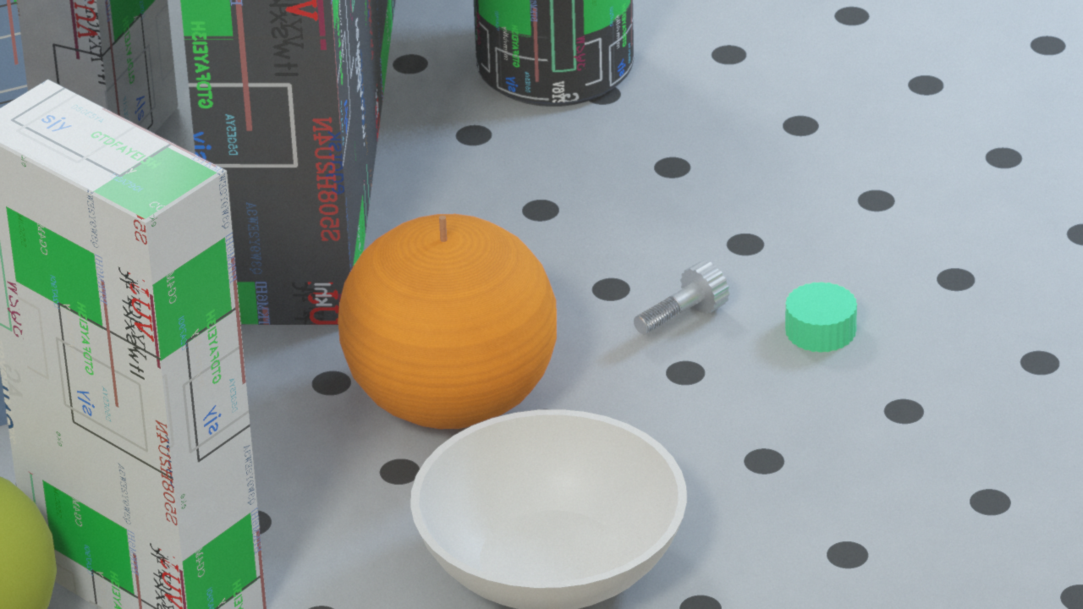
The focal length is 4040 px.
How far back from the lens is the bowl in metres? 1.46
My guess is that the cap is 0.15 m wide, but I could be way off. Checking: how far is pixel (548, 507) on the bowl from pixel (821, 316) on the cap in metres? 0.14
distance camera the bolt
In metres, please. 1.55
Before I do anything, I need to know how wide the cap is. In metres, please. 0.03
